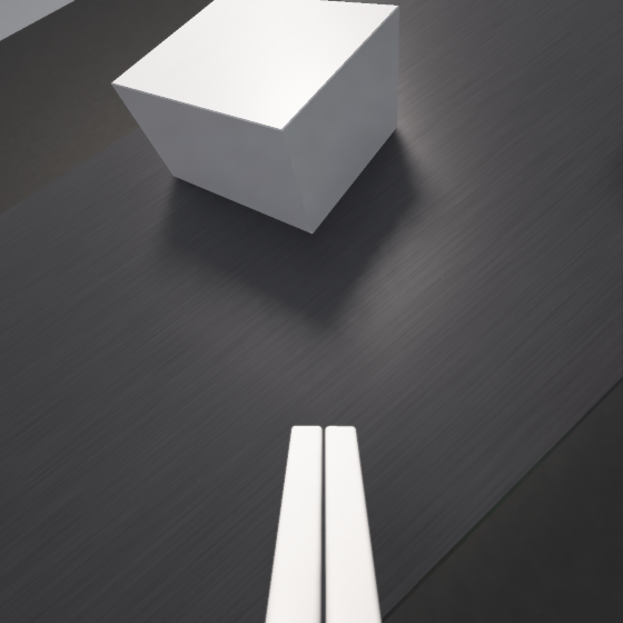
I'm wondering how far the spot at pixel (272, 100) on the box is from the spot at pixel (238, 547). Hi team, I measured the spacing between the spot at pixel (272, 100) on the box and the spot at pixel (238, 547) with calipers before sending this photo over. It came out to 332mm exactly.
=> 332mm
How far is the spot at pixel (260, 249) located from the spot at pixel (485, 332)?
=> approx. 224mm
